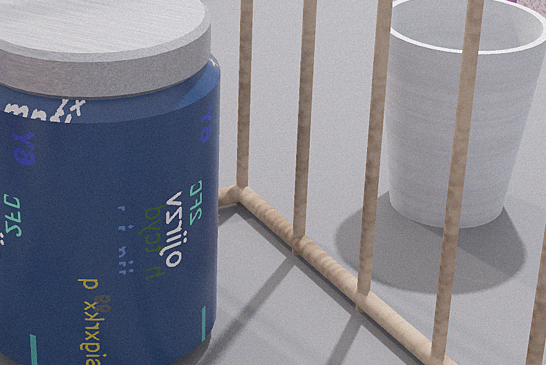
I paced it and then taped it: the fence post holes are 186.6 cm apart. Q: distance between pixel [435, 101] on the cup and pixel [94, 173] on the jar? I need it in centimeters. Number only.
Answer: 16.5
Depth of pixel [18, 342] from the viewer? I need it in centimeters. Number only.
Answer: 45.2
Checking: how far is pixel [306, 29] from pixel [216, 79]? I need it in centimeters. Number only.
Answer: 6.7
